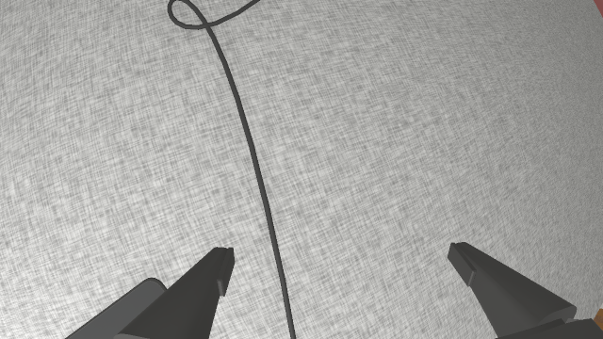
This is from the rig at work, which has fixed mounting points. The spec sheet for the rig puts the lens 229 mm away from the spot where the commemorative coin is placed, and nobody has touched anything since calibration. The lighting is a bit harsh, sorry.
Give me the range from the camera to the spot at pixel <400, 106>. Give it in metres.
About 0.302 meters.
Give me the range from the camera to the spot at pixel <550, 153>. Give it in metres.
About 0.377 meters.
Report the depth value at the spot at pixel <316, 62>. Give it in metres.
About 0.284 meters.
